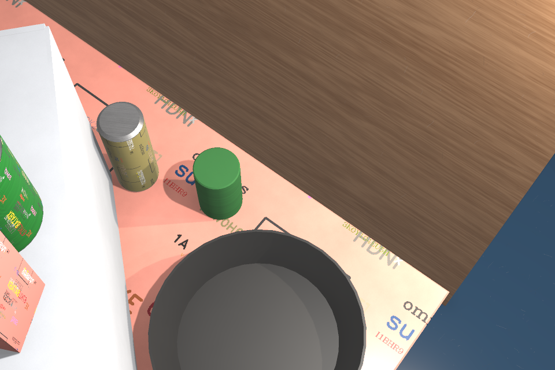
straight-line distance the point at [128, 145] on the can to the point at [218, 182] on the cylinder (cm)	10.9
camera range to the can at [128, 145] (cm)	82.4
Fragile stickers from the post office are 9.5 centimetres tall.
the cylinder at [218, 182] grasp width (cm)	5.2
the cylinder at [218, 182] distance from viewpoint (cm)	83.8
